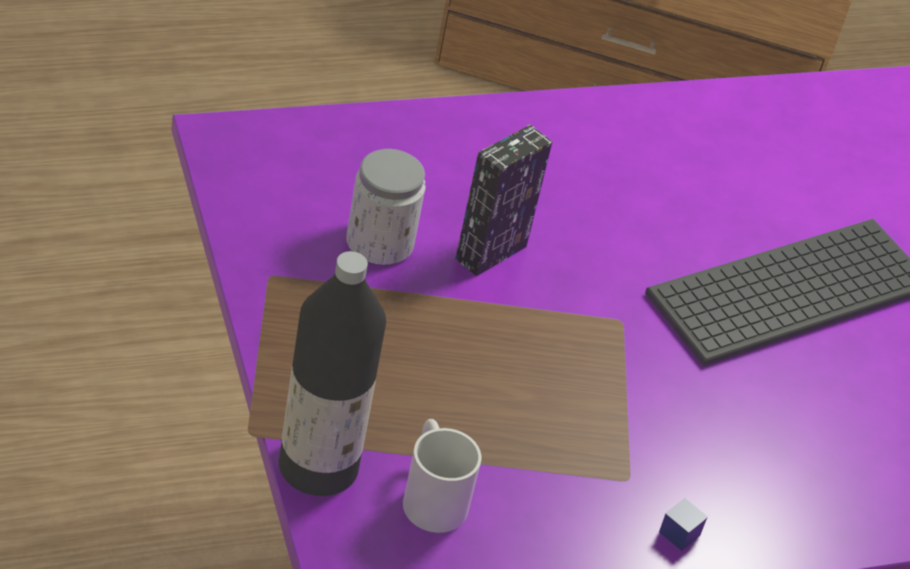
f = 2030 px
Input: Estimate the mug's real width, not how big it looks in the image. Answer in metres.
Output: 0.07 m
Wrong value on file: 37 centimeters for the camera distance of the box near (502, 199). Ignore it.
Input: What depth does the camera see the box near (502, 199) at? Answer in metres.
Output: 2.38 m
